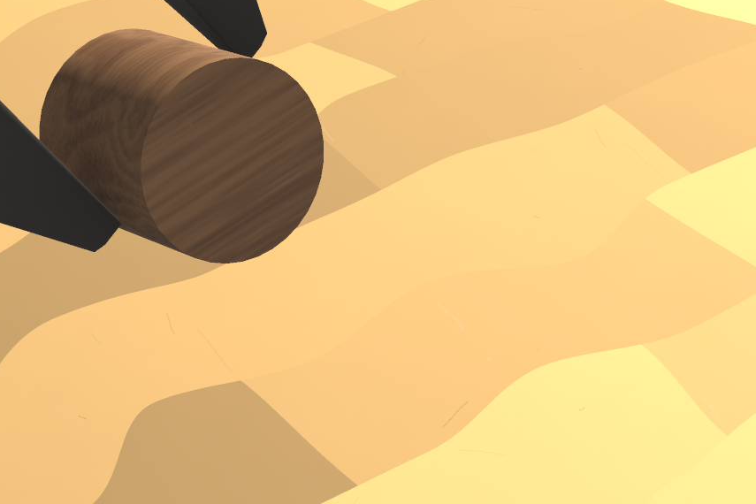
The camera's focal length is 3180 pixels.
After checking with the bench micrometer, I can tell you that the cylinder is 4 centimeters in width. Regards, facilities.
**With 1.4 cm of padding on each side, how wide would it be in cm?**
6.8 cm

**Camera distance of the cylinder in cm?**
Approx. 62.5 cm

